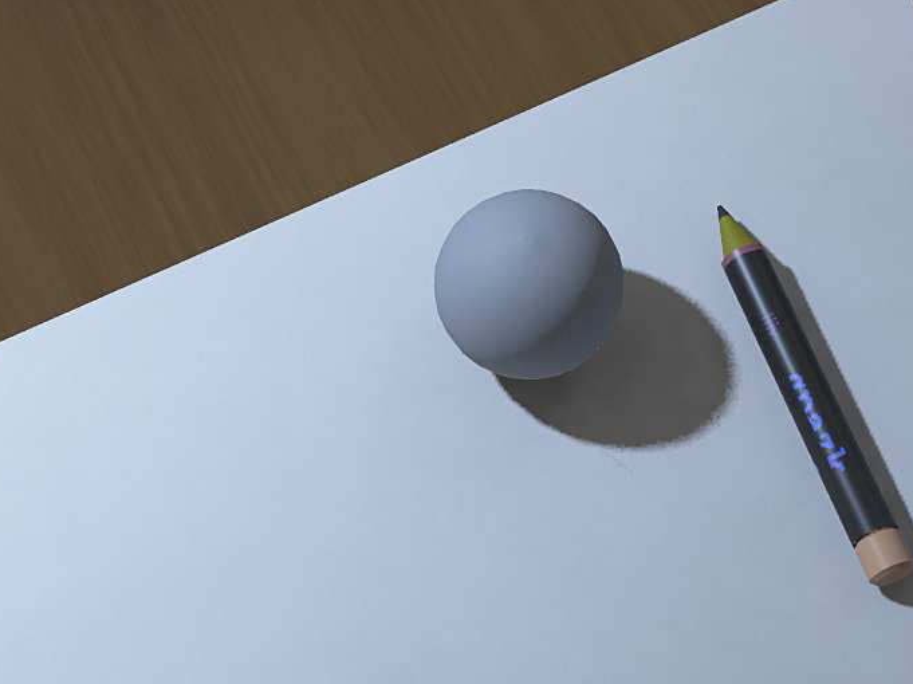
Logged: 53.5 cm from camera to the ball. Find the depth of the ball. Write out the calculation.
Distance ~ 53.5 cm (given)
So the depth is 53.5 cm.
